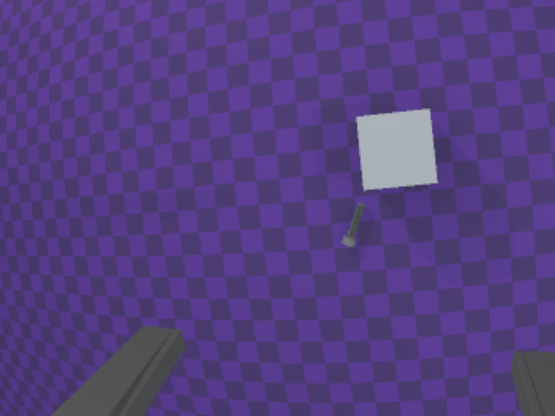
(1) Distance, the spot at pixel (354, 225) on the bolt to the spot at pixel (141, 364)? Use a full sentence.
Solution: As the crow flies, the spot at pixel (354, 225) on the bolt to the spot at pixel (141, 364) is 14.6 cm.
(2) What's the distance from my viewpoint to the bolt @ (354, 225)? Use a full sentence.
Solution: The camera sees the bolt @ (354, 225) at a depth of 21.5 cm.
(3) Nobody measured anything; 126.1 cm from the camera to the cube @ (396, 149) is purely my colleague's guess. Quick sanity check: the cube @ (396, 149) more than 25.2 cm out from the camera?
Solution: no
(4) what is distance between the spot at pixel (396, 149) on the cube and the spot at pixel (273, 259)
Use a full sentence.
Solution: Going straight from the spot at pixel (396, 149) on the cube to the spot at pixel (273, 259) covers 8.9 cm.
